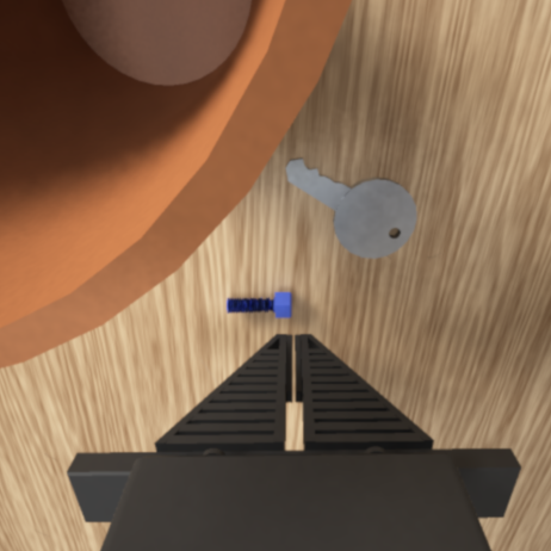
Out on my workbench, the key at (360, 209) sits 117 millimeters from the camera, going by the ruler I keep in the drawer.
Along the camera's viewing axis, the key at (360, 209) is 117 millimeters out.
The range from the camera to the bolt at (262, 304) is 129 millimeters.
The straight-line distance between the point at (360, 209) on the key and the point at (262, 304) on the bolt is 41 millimeters.
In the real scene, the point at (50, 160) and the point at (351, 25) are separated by 77 millimeters, point to point.
